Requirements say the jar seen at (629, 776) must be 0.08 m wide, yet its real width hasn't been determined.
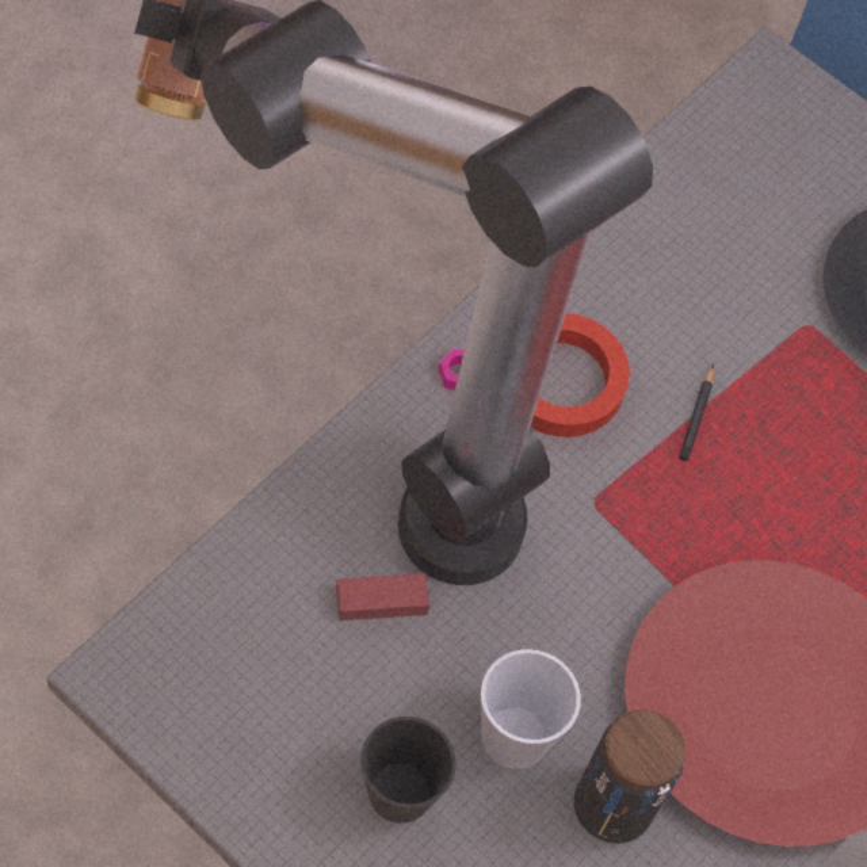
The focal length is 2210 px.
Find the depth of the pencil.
1.91 m
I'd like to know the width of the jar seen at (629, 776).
0.06 m
